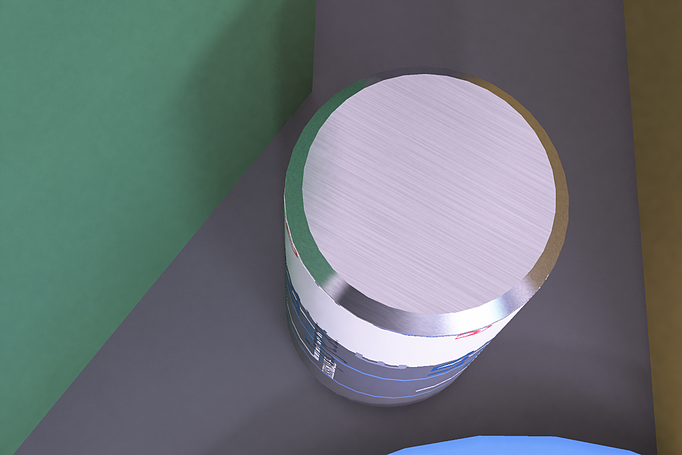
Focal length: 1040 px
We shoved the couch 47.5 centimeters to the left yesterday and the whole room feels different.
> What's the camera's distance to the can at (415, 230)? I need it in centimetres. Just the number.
23.3
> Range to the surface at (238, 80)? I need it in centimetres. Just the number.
29.9
